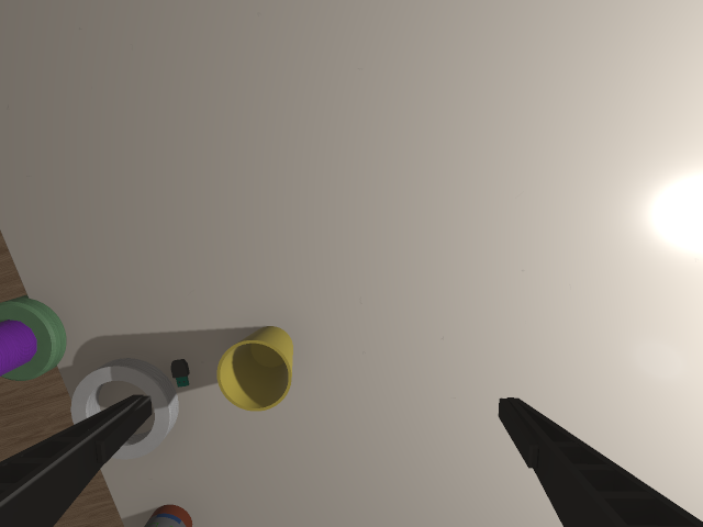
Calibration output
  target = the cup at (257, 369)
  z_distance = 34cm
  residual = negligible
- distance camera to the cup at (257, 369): 34cm.
